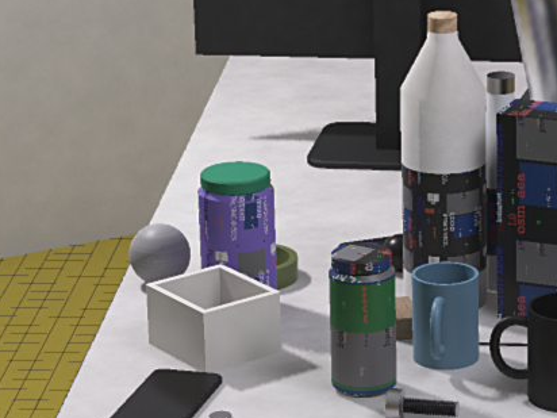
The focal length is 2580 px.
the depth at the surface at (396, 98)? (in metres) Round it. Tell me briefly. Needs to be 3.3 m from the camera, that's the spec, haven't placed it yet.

The scene depth at the surface at (396, 98) is 3.2 m.

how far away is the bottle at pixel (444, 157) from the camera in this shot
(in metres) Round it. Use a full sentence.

In camera coordinates, the bottle at pixel (444, 157) has a depth of 2.6 m.

